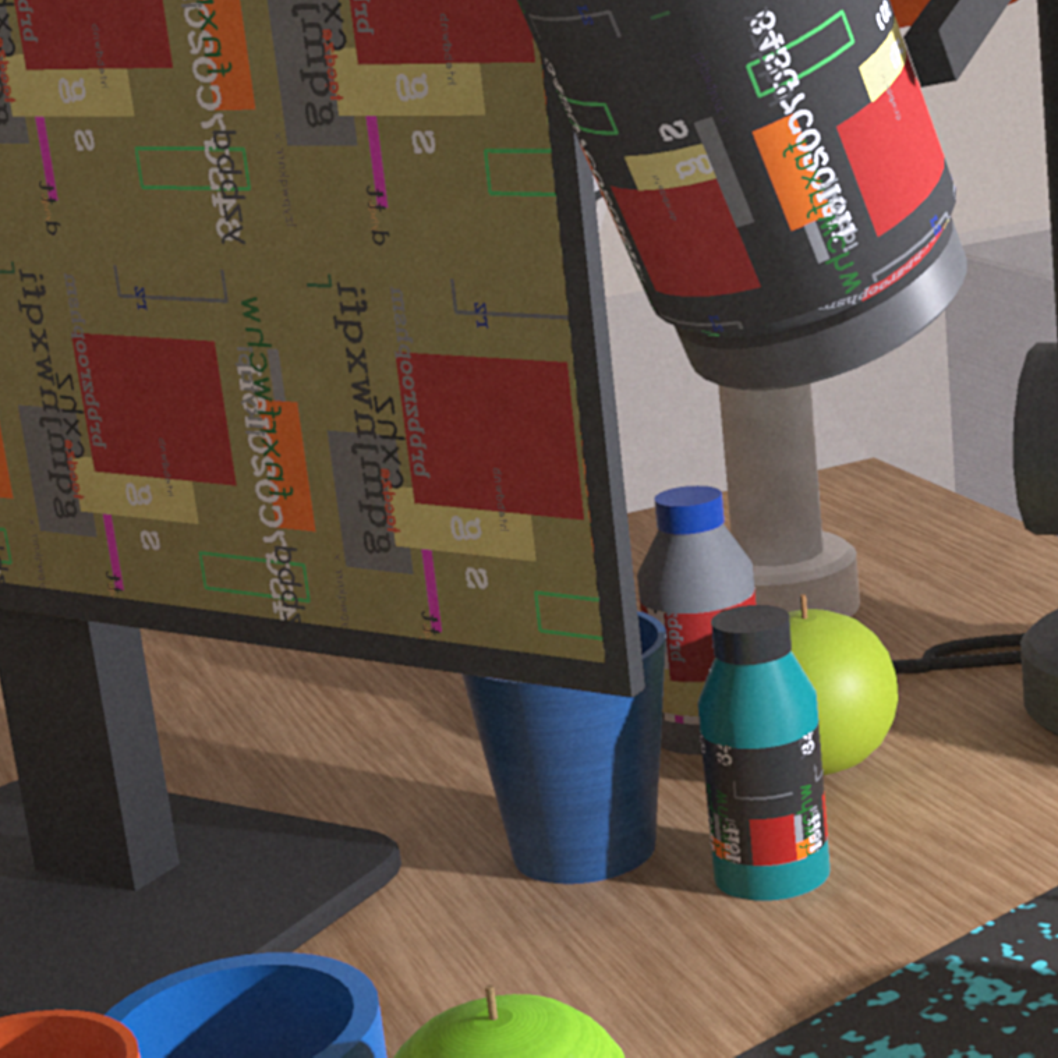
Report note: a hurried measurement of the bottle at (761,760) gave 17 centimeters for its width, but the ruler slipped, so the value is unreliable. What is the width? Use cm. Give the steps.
Distance from the camera ≈ 85.7 cm
Endpoints: (703, 757), (820, 747)
Apparent size = √((820 - 703)² + (757 - 747)²) = 117 px
Focal length ≈ 2250 px
Actual size = distance from the camera · apparent size / focal length = 85.7 · 117 / 2250 = 4.5 cm
